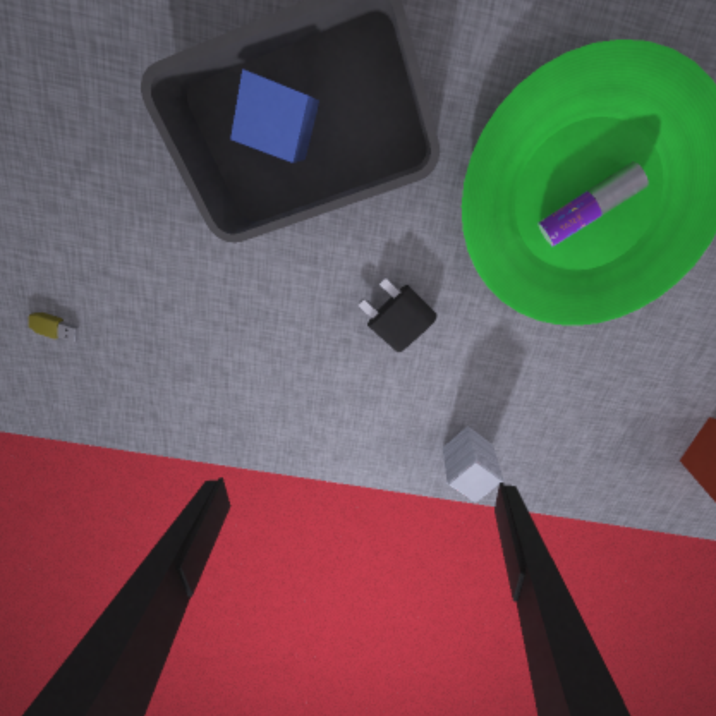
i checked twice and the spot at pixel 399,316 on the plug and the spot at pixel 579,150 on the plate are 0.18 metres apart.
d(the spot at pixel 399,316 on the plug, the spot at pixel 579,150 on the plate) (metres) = 0.18
